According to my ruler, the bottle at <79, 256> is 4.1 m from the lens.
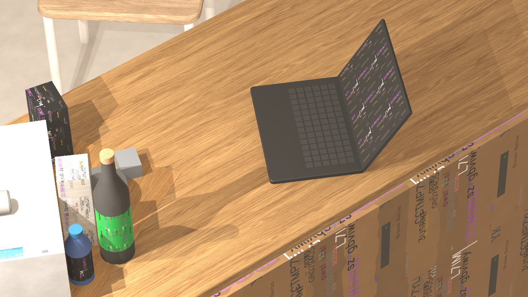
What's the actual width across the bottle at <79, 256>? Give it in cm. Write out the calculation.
Distance = 410.0 cm (given)
Edges: (65, 256), (91, 253)
Span in pixels = √((91 − 65)² + (256 − 253)²) = 26 px
Focal length ≈ 1940 px
Real span = distance × span in pixels / focal length = 410.0 × 26 / 1940 = 5.5 cm
